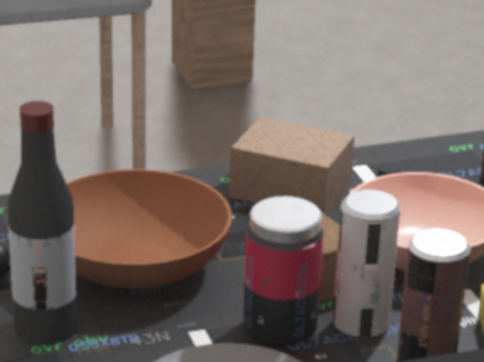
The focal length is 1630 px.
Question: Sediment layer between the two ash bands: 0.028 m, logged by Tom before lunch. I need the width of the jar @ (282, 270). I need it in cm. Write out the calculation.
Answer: Distance from the camera ≈ 148.5 cm
Edges: (246, 269), (320, 272)
Apparent size = √((320 - 246)² + (272 - 269)²) = 74 px
Physical size = distance from the camera · apparent size / focal length = 148.5 · 74 / 1630 = 6.7 cm
